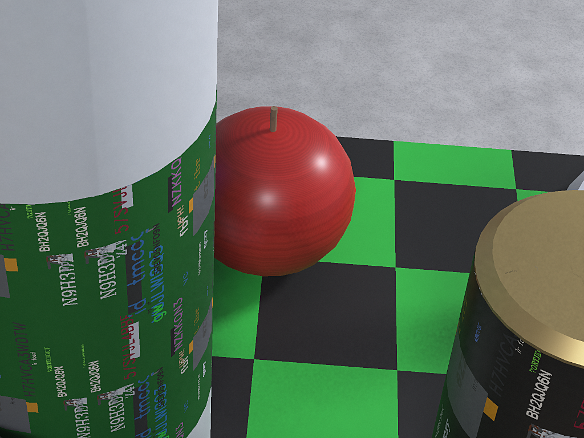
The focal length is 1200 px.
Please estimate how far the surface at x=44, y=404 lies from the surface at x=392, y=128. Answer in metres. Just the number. 1.38
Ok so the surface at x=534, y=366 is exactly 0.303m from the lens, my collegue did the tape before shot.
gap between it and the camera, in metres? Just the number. 0.303
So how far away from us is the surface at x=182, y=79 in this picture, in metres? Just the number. 0.272
